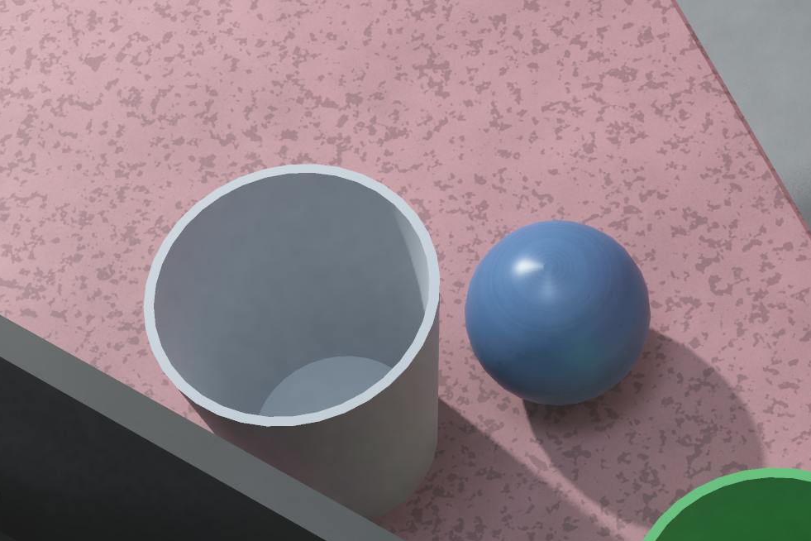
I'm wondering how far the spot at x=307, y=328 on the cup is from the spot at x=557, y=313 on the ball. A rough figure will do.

about 9 centimetres

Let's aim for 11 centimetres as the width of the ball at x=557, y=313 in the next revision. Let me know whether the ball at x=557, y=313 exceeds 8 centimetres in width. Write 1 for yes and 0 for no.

0

